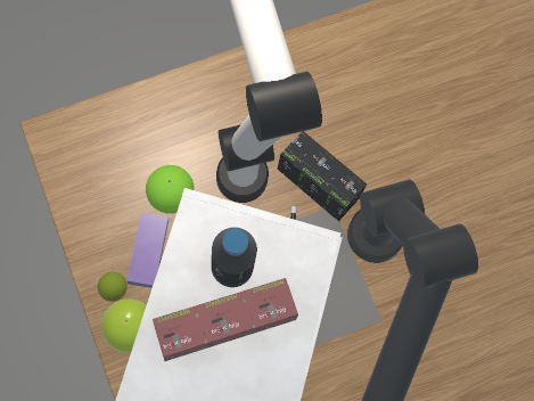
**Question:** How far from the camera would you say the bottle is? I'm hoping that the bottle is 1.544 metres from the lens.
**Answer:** 1.171 metres.

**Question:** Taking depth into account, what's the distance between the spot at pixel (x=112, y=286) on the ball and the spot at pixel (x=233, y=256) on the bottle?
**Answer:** 0.437 metres.

